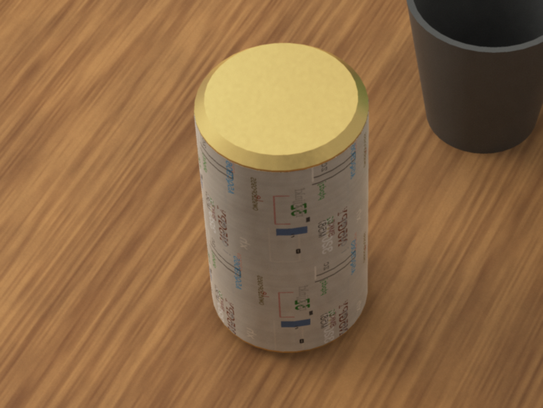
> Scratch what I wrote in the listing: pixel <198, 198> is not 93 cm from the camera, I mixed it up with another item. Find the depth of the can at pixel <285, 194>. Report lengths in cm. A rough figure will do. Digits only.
68
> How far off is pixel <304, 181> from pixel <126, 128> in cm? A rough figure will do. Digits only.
19
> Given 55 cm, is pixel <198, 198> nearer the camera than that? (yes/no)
No.
